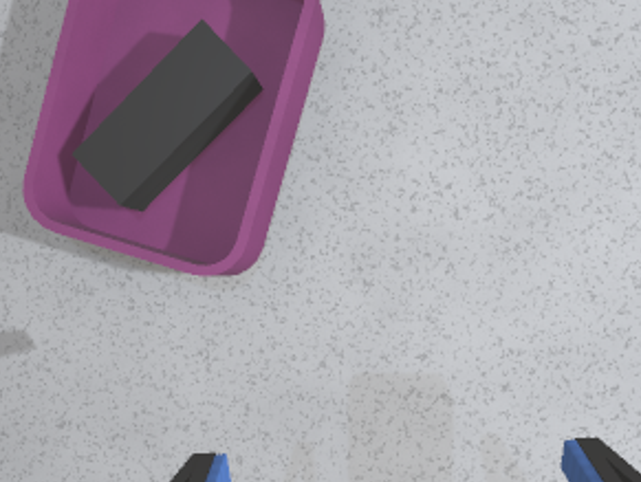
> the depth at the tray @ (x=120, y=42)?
22.1 cm
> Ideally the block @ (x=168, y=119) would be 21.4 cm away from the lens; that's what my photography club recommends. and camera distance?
19.7 cm
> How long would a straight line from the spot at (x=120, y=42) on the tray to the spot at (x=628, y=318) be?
23.5 cm
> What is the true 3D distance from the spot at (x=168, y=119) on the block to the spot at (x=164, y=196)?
3.3 cm
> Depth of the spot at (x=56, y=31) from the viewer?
22.8 cm
